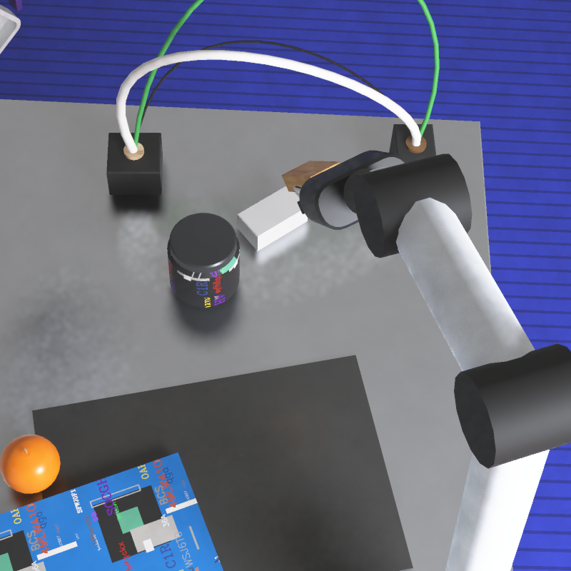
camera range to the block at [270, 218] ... 1.64 metres.
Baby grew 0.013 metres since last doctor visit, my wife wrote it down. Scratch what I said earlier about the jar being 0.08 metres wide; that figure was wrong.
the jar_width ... 0.09 metres.
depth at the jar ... 1.53 metres.
